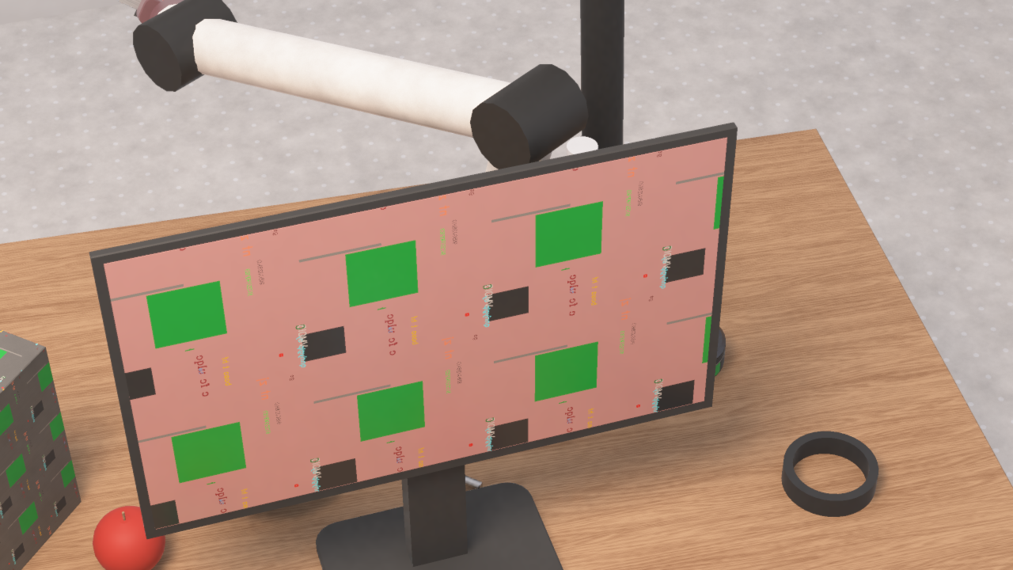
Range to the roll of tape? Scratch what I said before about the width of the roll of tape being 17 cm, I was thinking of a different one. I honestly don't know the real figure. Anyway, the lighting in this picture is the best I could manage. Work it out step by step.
Actual span ≈ 9.3 cm
Edge pixels: (783, 467), (877, 480)
Span in the image = sqrt((877 - 783)^2 + (480 - 467)^2) = 95 px
Focal length ≈ 1940 px
Distance = focal length * actual span / span in the image = 1940 * 9.3 / 95 = 189.9 cm
